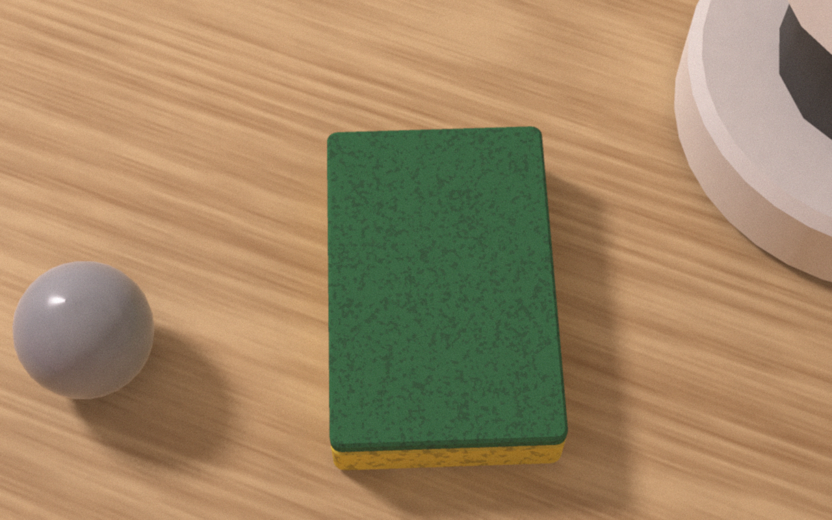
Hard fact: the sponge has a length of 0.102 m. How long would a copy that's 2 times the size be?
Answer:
0.204 m
